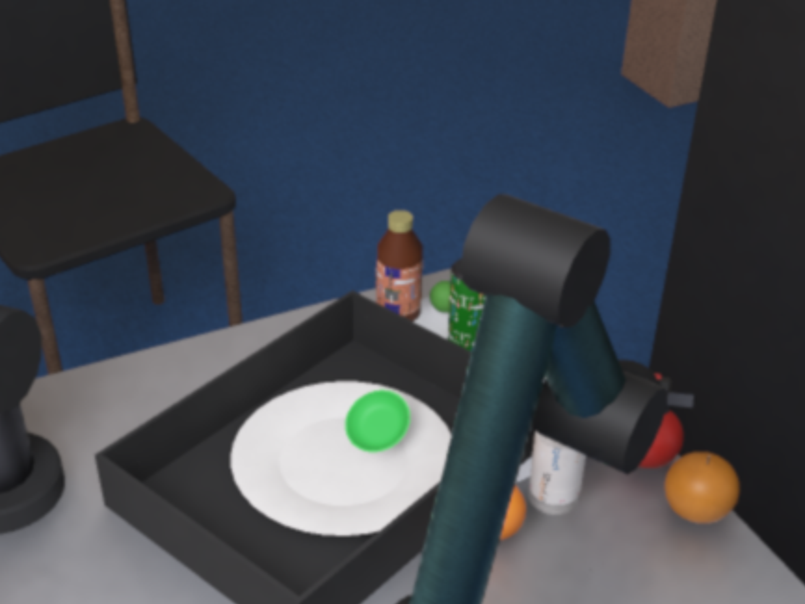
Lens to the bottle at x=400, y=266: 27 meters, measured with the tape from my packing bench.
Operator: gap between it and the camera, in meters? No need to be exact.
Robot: About 1.5 meters, going by the photo. Is 27 meters a typo?
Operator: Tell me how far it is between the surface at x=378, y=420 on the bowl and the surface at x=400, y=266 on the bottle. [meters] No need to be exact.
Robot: Around 0.2 meters
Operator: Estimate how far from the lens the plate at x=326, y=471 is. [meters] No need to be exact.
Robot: Around 1.3 meters
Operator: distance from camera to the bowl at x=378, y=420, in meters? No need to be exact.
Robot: Around 1.4 meters
